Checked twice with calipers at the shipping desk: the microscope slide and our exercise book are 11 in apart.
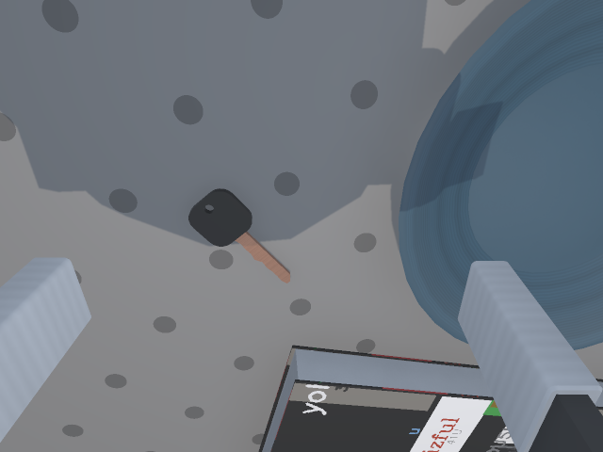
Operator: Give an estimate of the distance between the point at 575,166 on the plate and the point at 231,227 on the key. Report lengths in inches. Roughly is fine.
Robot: 6 in.
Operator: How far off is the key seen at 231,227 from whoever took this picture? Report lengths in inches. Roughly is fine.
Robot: 7 in.
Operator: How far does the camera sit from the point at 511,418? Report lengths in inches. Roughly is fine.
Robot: 3 in.
